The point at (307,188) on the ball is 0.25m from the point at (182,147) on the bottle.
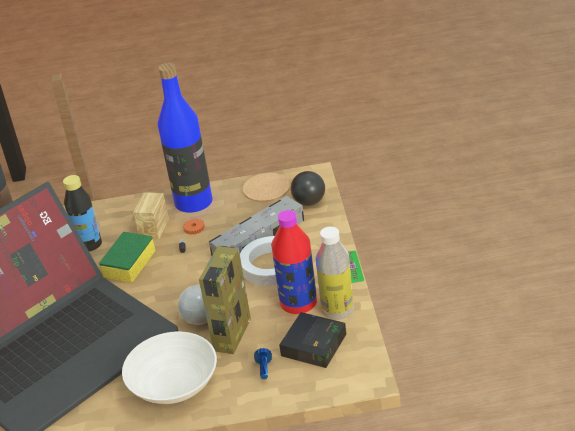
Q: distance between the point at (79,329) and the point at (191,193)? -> Approx. 0.38m
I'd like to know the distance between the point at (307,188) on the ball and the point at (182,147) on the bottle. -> 0.25m
